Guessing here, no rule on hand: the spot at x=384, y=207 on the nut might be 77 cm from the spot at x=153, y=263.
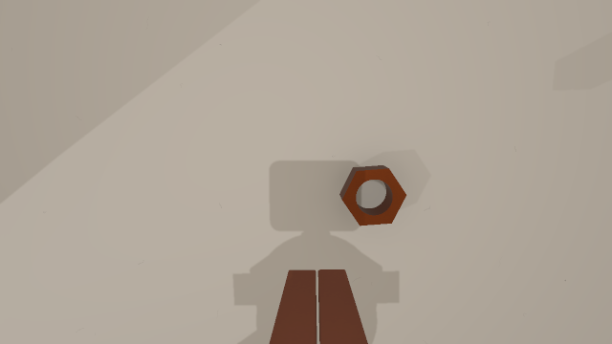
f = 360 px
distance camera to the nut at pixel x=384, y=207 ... 21.2 cm
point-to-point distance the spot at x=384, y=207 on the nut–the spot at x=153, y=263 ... 14.9 cm
